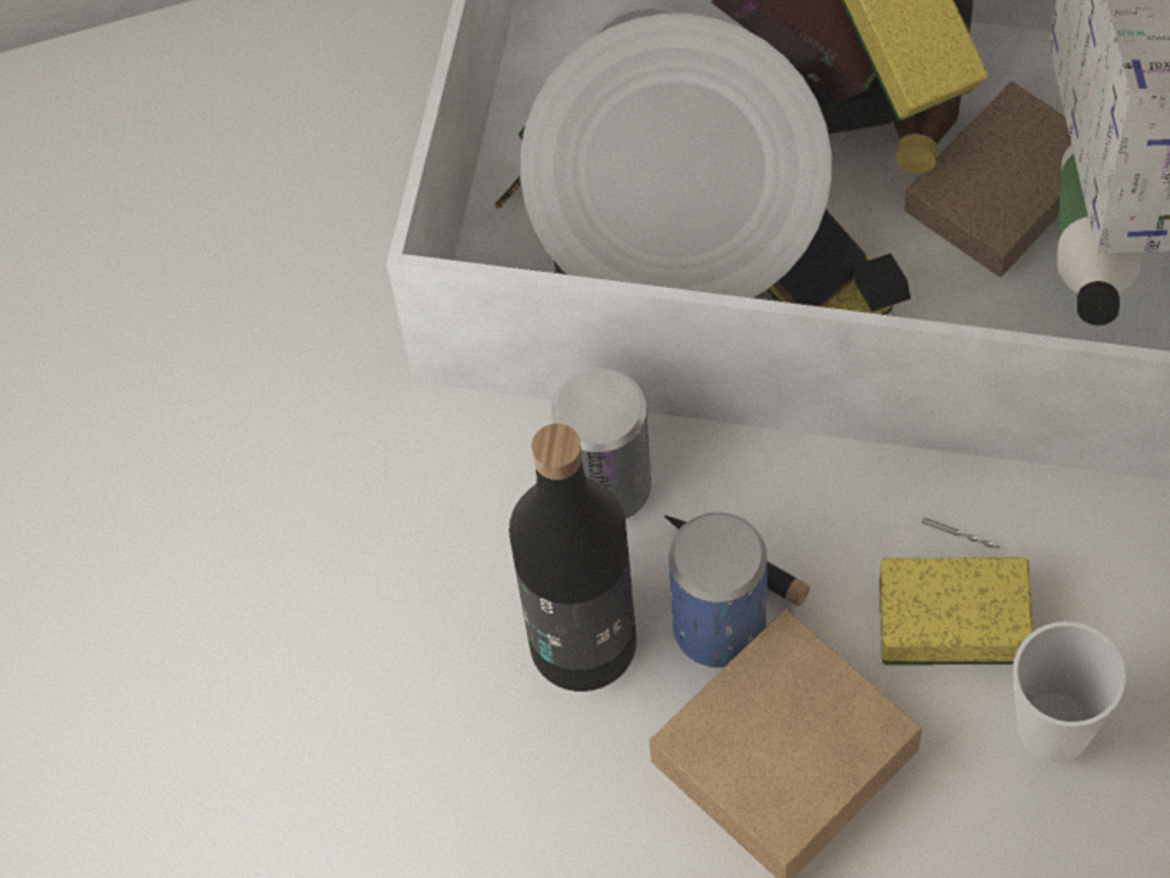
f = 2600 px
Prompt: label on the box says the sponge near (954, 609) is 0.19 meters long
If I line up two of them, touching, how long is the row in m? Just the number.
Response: 0.38

